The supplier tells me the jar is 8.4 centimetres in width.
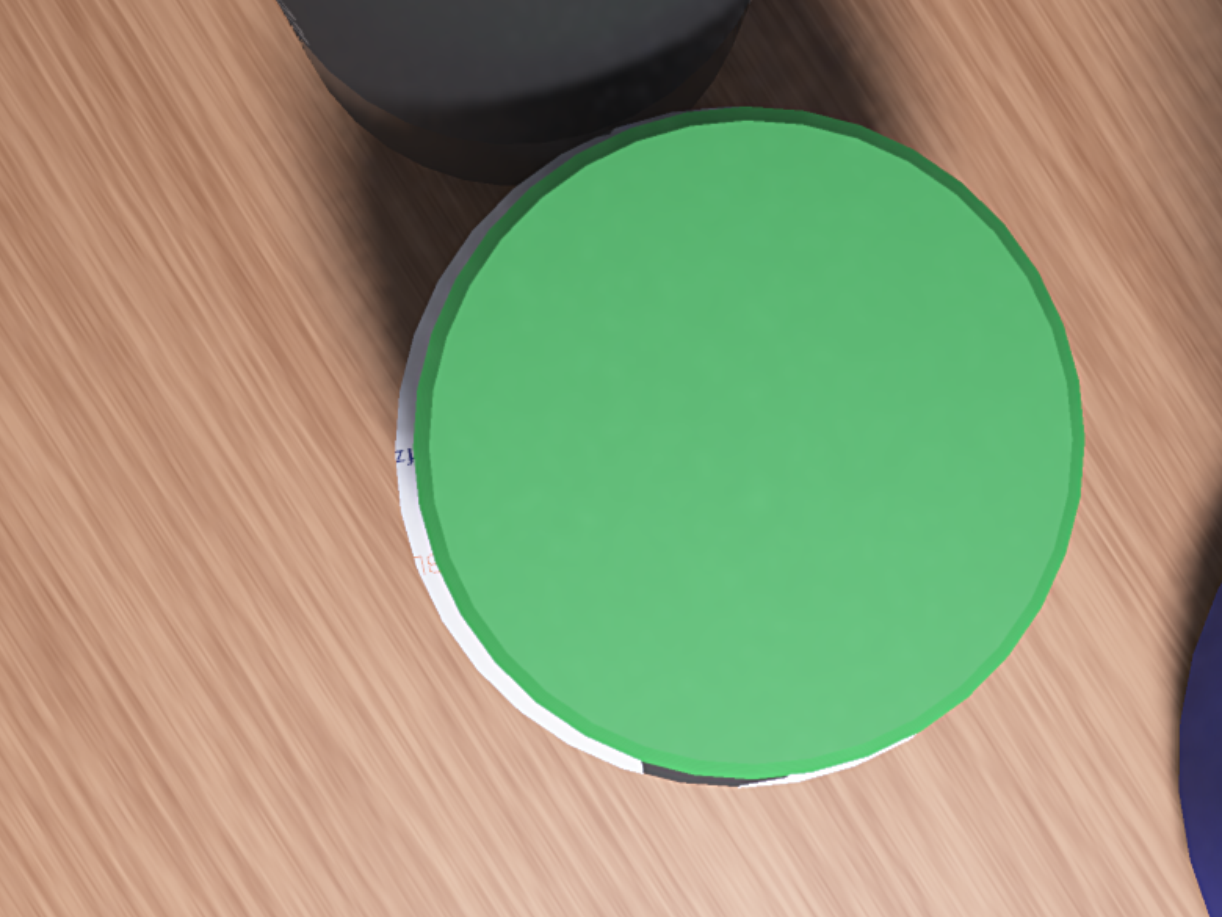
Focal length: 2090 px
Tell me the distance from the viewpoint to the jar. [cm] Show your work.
Physical size ≈ 8.4 cm (given)
Edges: (398, 480), (1082, 412)
Size in the image = sqrt((1082 - 398)^2 + (480 - 412)^2) = 687 px
Distance from the camera = focal length * physical size / size in the image = 2090 * 8.4 / 687 = 25.6 cm
